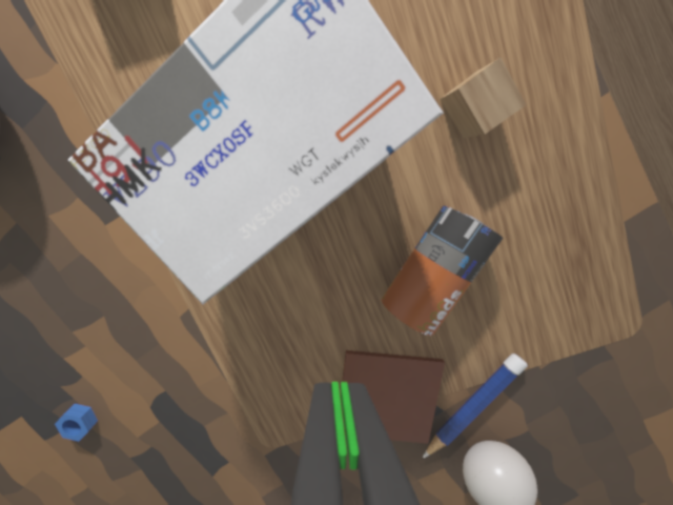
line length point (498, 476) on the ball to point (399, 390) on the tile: 69 millimeters.
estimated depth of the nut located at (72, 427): 210 millimeters.
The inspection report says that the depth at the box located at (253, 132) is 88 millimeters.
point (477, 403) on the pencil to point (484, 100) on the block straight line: 173 millimeters.
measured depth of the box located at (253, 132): 88 millimeters.
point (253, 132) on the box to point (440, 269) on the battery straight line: 114 millimeters.
